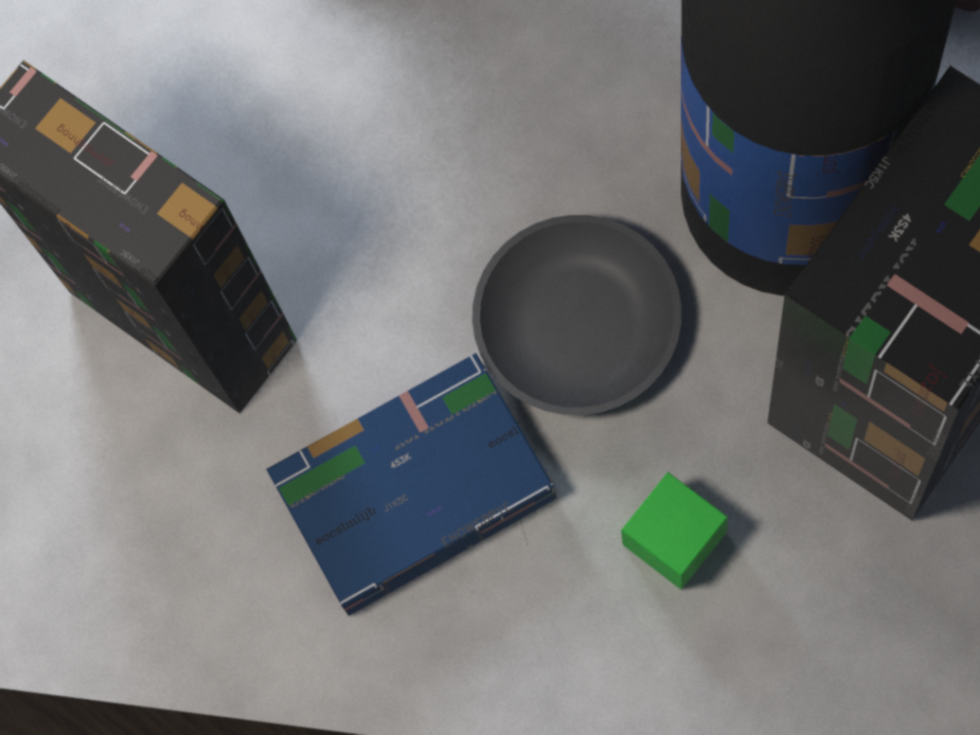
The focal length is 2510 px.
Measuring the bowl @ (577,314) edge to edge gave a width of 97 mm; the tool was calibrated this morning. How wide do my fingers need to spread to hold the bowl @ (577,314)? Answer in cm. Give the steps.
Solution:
Physical size ≈ 9.7 cm (as stated)
So the width is 9.7 cm.
